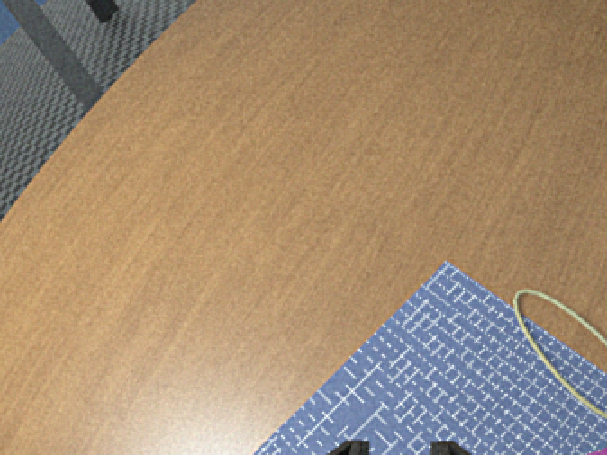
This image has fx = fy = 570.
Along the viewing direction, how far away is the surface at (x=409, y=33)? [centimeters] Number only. 67.9
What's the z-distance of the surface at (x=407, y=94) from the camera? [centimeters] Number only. 60.7
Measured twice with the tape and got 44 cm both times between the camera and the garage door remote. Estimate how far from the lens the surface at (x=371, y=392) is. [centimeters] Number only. 41.9
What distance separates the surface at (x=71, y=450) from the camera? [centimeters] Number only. 50.7
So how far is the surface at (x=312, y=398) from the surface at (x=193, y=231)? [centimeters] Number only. 25.2
